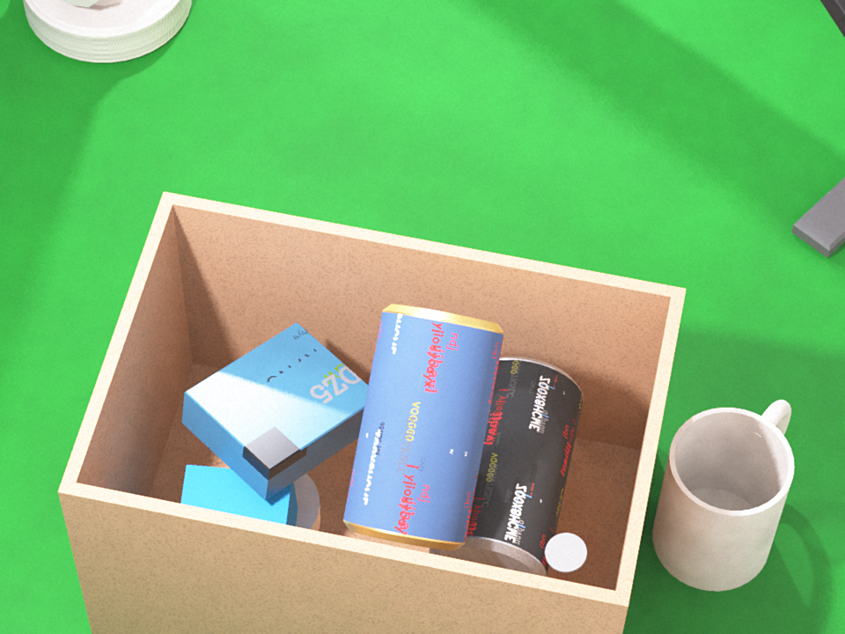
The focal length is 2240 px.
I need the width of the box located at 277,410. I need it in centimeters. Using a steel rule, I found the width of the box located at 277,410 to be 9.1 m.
It looks closer to 9.1 cm, so I'd double-check that 9.1 m.
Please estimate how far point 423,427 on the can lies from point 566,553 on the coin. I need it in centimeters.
12 cm
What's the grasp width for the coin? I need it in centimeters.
2.2 cm
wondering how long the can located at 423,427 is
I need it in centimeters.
12.1 cm
